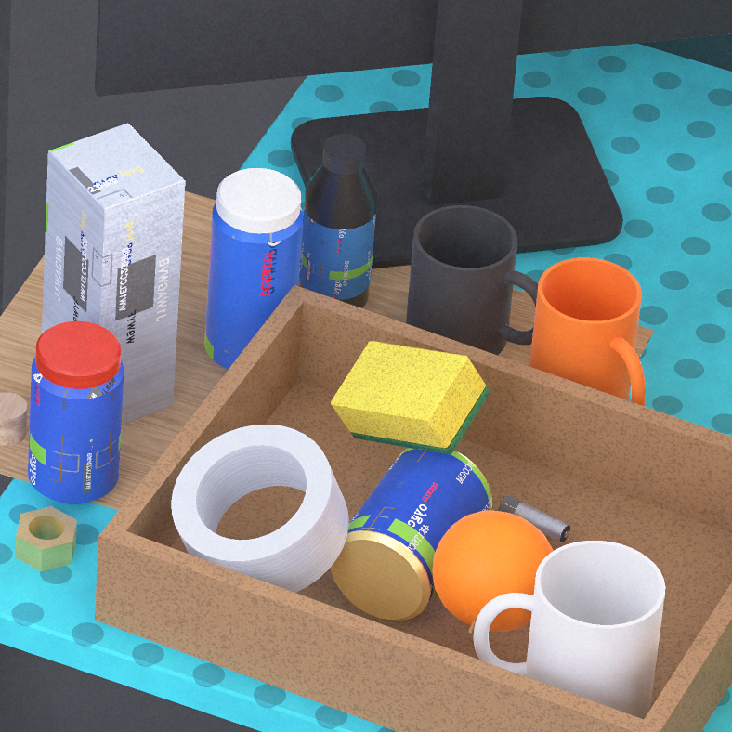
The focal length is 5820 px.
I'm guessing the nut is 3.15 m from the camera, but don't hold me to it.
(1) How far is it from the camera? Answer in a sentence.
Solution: The depth is 3.95 m.
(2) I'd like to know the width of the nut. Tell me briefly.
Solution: Just about 0.04 m.
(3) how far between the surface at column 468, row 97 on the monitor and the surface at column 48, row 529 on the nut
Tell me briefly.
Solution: Approximately 0.48 m.
